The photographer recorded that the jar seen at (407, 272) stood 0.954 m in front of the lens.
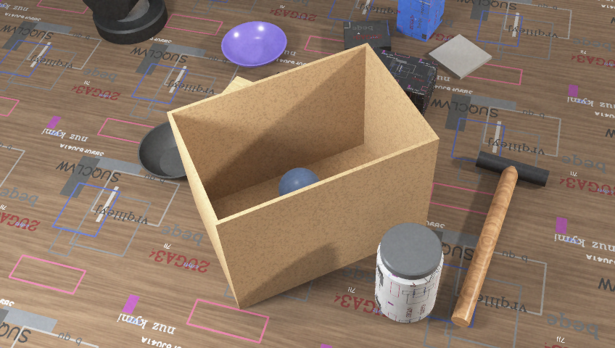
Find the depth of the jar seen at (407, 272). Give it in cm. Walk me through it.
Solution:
Distance = 95.4 cm (given)
There's nothing to calculate: the depth is 95.4 cm.
